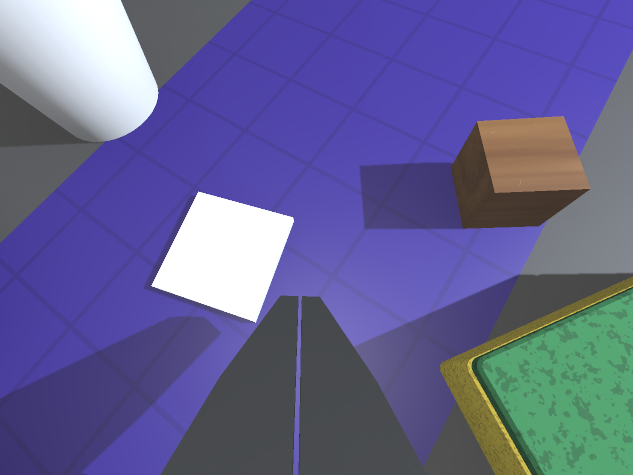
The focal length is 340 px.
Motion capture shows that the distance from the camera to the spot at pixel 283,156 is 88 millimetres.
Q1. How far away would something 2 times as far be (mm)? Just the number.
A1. 176

